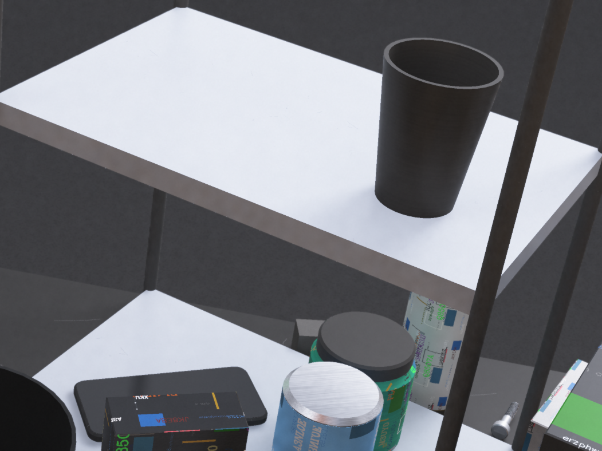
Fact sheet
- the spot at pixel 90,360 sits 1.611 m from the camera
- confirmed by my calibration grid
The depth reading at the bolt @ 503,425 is 1.628 m.
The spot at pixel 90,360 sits 1.611 m from the camera.
